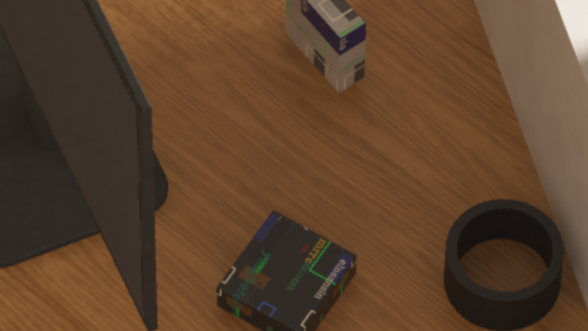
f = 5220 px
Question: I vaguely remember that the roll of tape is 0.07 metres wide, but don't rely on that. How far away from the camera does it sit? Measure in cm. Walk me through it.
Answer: Physical size ≈ 9.2 cm
Edges: (445, 261), (562, 268)
Size in pixels = √((562 - 445)² + (268 - 261)²) = 117 px
Distance = focal length × physical size / size in pixels = 5220 × 9.2 / 117 = 410.5 cm
